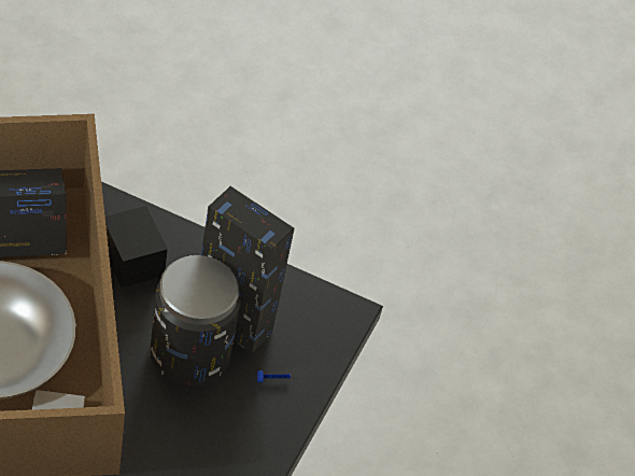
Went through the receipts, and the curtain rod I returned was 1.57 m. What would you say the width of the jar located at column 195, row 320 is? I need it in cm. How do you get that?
Distance from the camera ~ 171.8 cm
Edges: (154, 315), (236, 325)
Apparent span = sqrt((236 - 154)**2 + (325 - 315)**2) = 83 px
Focal length ~ 1650 px
Real span = distance from the camera * apparent span / focal length = 171.8 * 83 / 1650 = 8.6 cm
